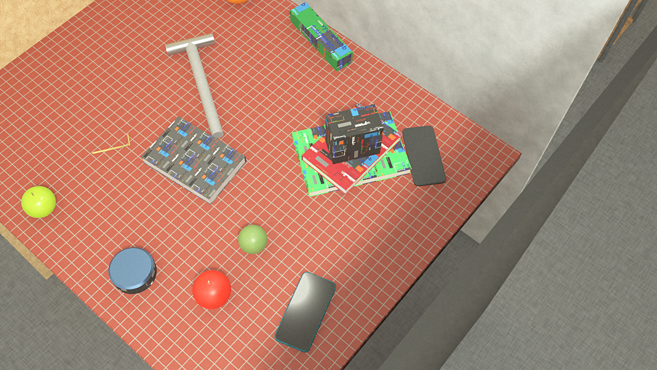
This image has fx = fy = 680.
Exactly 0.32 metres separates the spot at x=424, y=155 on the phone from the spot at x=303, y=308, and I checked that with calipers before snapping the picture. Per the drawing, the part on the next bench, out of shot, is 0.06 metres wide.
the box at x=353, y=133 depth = 1.01 metres
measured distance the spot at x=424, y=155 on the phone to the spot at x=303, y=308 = 0.32 metres
